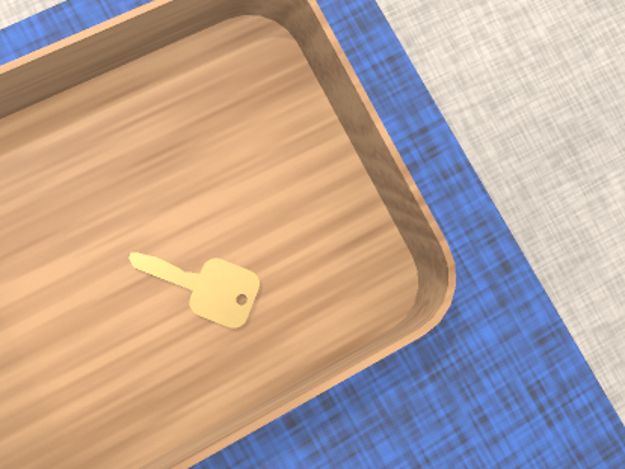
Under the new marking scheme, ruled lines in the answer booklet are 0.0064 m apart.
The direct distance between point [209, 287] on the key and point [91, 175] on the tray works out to 0.06 m.
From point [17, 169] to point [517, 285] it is 0.19 m.
